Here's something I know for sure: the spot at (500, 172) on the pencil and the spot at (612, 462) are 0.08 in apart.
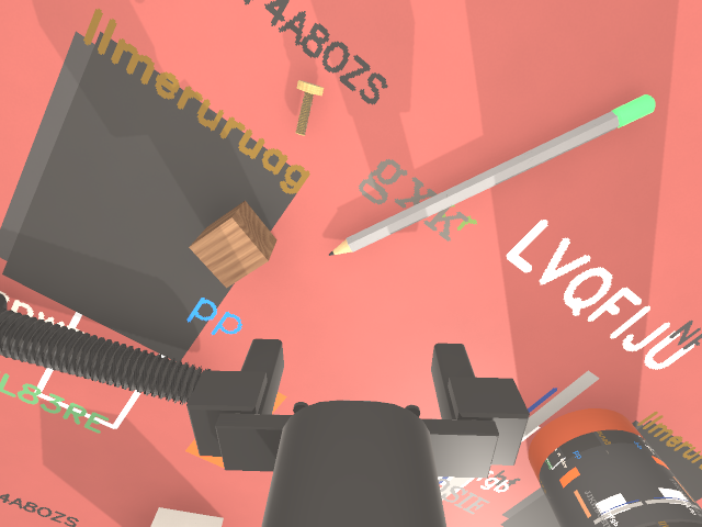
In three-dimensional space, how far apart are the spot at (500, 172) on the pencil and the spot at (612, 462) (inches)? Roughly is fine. It looks closer to 6 in, so I'd double-check that 0.08 in.
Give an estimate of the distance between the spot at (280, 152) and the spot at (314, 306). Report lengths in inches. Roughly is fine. roughly 3 in
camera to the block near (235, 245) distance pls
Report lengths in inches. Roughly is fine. 6 in, roughly.
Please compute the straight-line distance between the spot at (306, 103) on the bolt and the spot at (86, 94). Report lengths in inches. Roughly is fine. I get 3 in.
